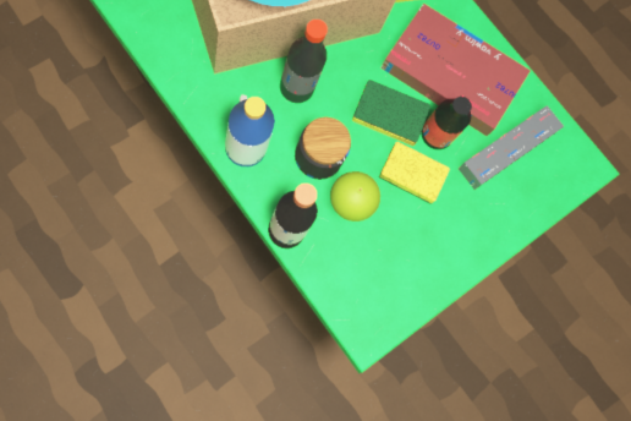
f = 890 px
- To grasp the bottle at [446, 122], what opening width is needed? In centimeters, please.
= 5
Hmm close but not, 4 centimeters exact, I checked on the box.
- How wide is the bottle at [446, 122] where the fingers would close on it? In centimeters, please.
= 4
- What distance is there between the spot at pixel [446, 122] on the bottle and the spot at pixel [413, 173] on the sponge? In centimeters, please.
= 8
